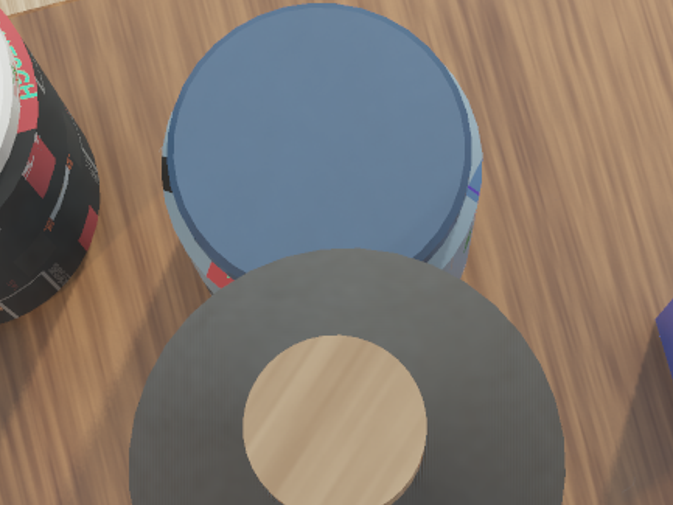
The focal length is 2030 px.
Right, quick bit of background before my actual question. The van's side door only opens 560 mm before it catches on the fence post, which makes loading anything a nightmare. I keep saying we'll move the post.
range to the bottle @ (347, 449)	330 mm
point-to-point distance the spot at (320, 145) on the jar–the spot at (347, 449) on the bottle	219 mm
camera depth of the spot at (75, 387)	647 mm
